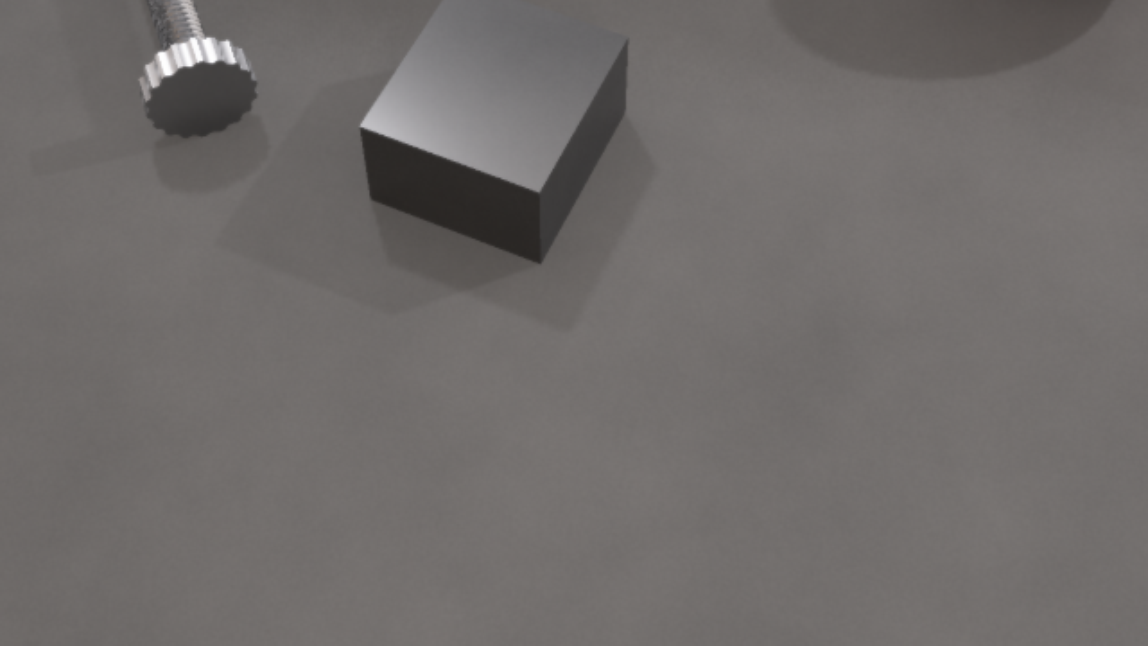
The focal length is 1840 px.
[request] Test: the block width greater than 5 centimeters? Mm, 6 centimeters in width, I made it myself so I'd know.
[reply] yes
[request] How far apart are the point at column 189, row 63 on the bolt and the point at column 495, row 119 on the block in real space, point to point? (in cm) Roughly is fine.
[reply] 8 centimeters
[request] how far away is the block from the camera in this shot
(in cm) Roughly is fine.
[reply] That's 47 centimeters.
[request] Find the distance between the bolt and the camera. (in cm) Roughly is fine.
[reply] It's 49 centimeters away.
